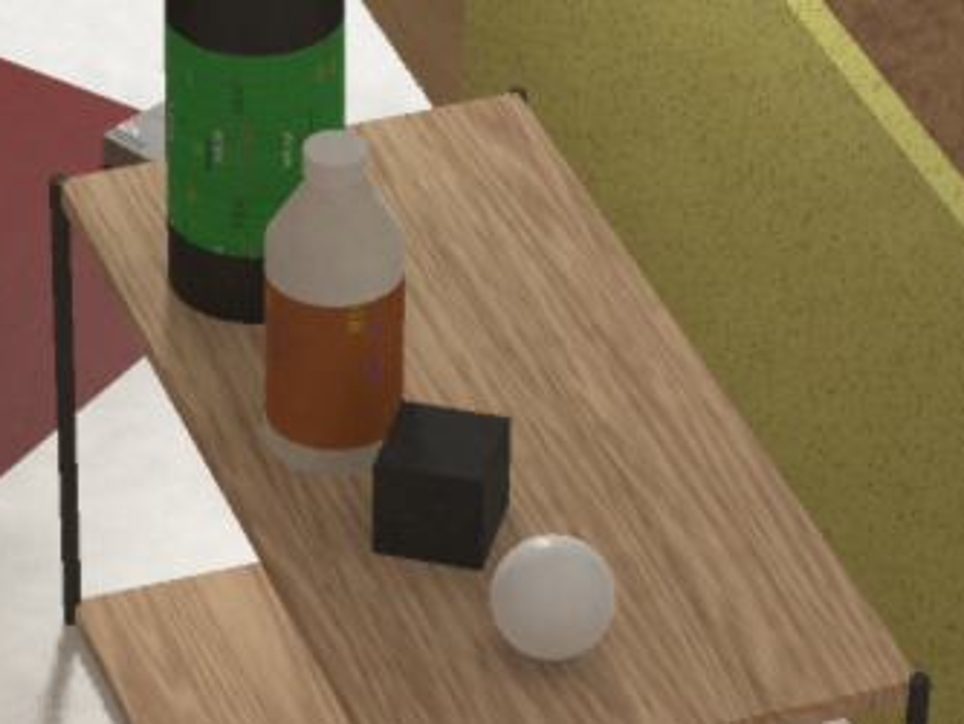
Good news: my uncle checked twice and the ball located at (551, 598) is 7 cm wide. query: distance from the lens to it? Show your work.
Actual size ≈ 7.0 cm (given)
Edge pixels: (509, 640), (595, 554)
Size in the image = √((595 - 509)² + (640 - 554)²) = 122 px
Focal length ≈ 5660 px
Distance from the camera = focal length · actual size / size in the image = 5660 · 7.0 / 122 = 324.8 cm
